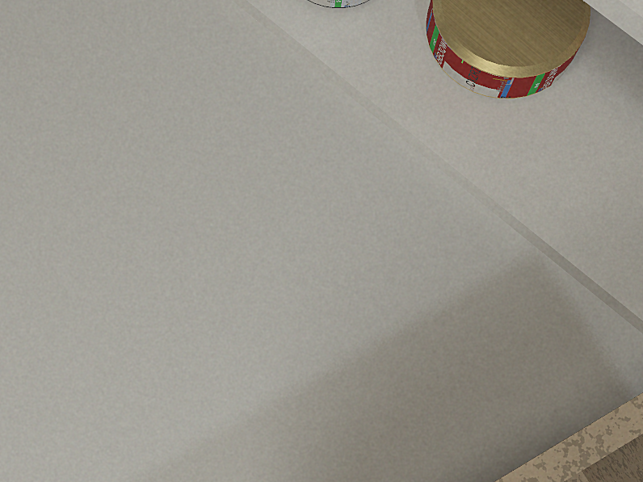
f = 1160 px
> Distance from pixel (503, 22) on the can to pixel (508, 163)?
approximately 75 millimetres
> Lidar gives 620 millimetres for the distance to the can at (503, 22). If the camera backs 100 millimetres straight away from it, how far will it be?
720 millimetres
